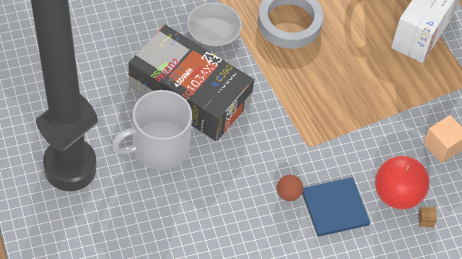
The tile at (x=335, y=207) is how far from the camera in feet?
6.5 ft.
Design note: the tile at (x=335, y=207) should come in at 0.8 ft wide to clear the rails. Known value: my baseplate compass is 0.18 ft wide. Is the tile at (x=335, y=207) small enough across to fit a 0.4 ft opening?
Yes.
